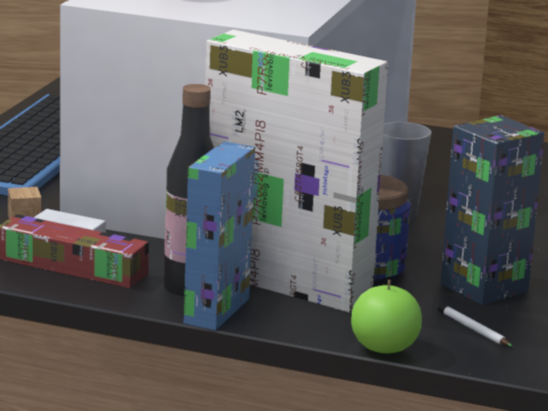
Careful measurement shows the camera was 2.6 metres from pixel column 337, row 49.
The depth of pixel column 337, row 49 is 2.6 metres.
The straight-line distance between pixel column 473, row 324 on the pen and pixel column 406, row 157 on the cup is 0.3 metres.
